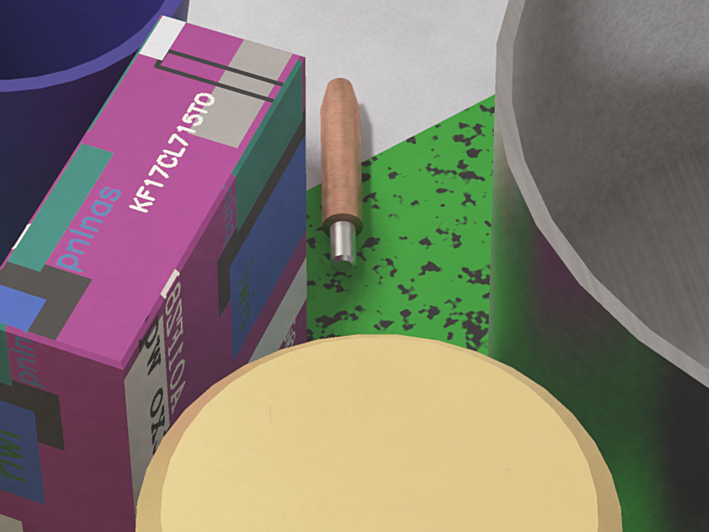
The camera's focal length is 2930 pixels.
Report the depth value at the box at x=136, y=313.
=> about 0.486m
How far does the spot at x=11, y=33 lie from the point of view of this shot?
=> about 0.605m
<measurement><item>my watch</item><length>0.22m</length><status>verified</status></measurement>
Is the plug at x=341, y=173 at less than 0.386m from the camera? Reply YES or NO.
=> NO
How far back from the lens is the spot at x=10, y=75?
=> about 0.612m
